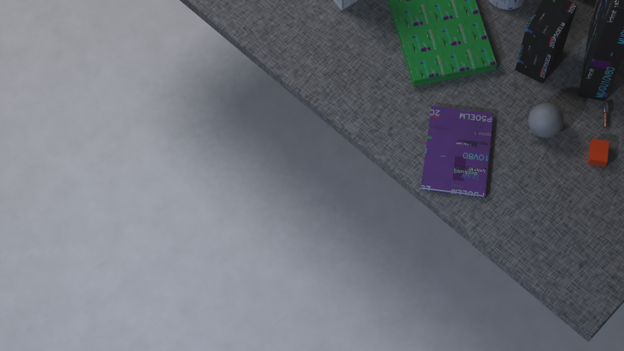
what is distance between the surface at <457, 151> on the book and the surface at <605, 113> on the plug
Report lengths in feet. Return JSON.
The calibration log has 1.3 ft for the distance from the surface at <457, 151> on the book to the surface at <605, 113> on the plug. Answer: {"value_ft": 1.3}
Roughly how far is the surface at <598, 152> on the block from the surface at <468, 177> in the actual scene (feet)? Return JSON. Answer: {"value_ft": 1.1}
